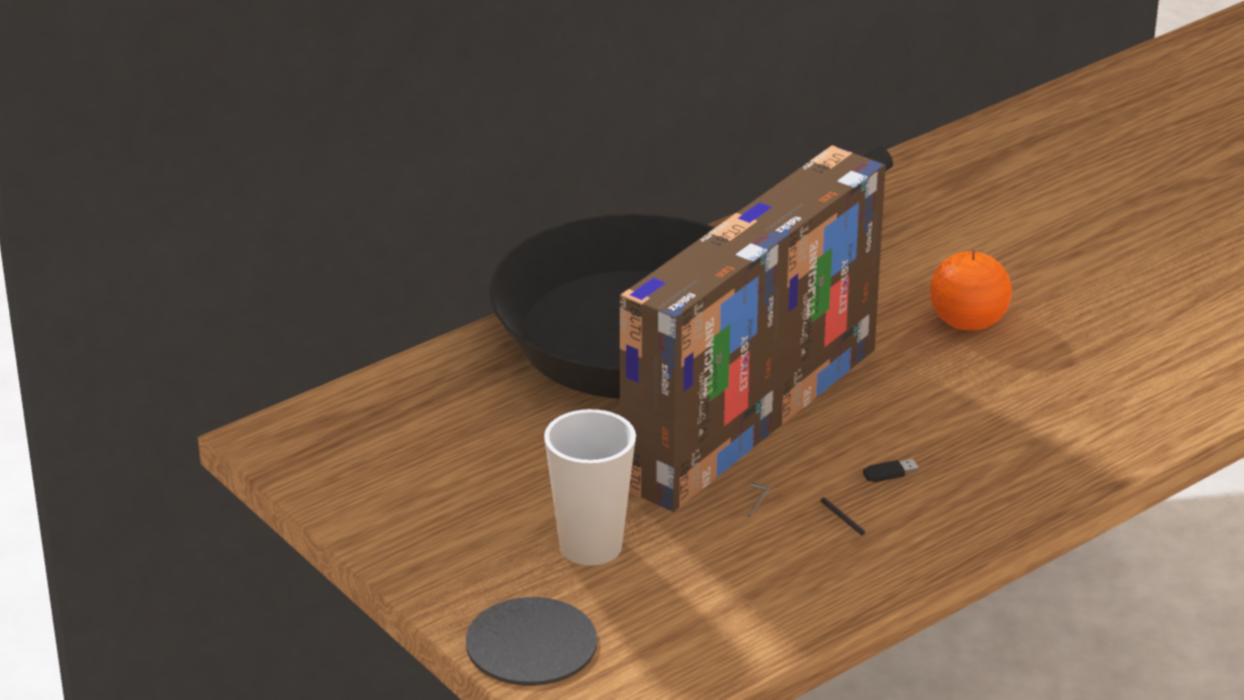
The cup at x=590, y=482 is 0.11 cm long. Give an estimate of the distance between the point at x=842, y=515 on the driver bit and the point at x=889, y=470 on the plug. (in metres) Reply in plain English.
Just about 0.07 m.

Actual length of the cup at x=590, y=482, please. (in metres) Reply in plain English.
It looks closer to 0.11 m, so I'd double-check that 0.11 cm.

